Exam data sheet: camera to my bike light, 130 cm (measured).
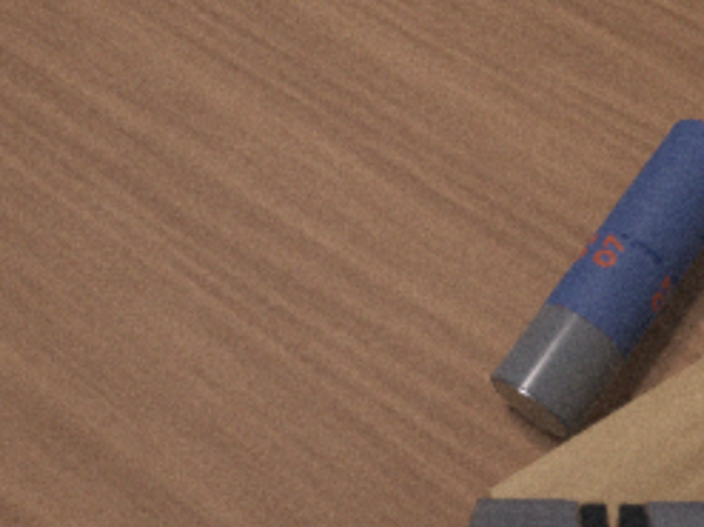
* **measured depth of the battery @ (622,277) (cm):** 13.3
